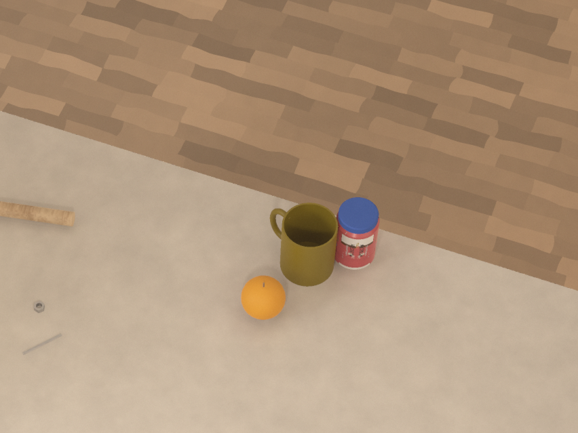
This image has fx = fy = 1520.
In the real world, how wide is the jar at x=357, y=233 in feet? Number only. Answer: 0.2
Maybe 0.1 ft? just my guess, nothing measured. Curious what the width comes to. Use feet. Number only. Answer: 0.2
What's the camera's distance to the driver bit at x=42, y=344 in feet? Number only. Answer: 7.9
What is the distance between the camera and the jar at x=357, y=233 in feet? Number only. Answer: 7.9
